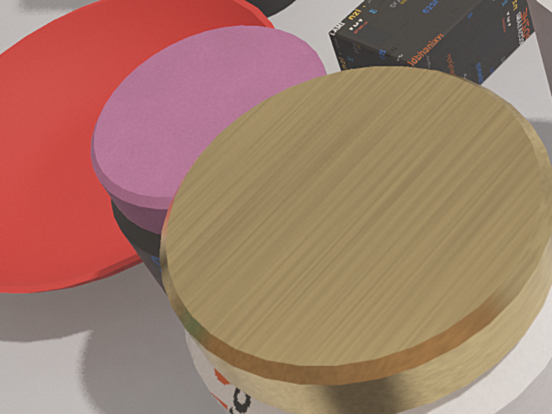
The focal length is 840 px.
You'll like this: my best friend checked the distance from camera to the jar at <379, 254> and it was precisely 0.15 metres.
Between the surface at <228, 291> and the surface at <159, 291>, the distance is 0.24 metres.
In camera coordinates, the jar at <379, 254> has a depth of 0.15 metres.
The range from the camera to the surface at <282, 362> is 0.14 metres.
